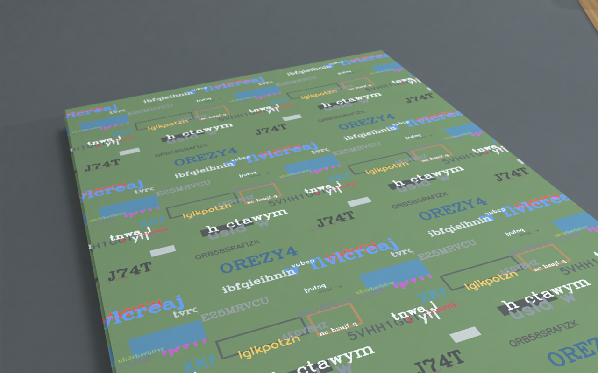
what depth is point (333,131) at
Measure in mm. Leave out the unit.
285
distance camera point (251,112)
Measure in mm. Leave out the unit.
303
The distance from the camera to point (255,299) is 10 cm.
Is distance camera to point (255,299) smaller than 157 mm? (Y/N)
Y.
